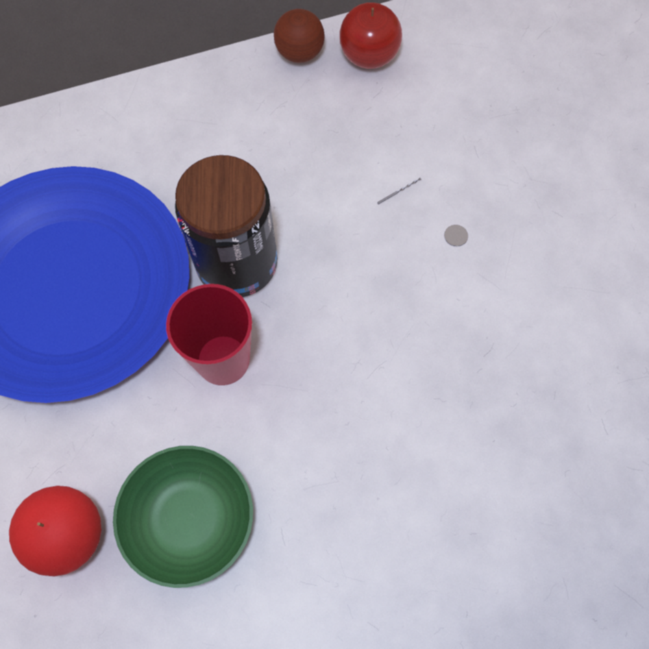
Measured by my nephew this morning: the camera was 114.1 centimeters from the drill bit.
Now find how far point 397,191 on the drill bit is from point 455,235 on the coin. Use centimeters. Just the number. 10.3
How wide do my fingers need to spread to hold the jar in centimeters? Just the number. 10.5
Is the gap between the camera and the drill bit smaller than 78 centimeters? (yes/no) no
